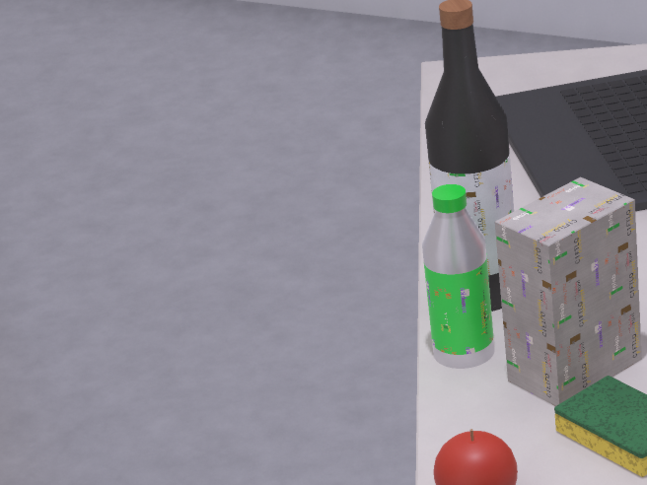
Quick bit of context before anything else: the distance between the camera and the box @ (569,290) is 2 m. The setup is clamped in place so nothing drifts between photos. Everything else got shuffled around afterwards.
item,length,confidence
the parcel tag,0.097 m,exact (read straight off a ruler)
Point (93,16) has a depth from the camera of 6 m.
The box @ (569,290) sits 2 m from the camera.
